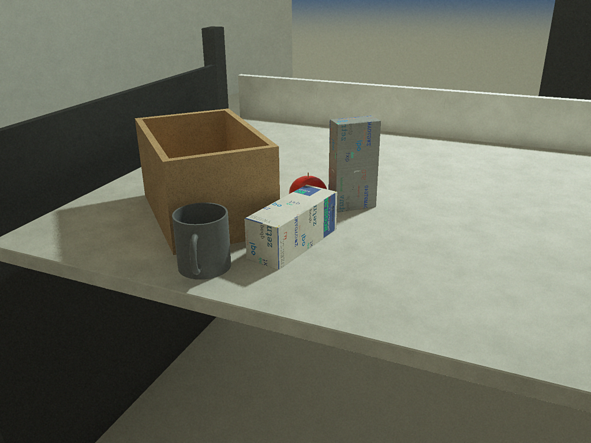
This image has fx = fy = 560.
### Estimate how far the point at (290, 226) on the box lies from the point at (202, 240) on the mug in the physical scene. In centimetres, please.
14.7 cm.

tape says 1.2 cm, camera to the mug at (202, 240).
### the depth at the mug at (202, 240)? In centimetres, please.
1.2 cm can't be right. It looks like about 86.4 cm.

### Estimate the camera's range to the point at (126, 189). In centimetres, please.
124.9 cm.

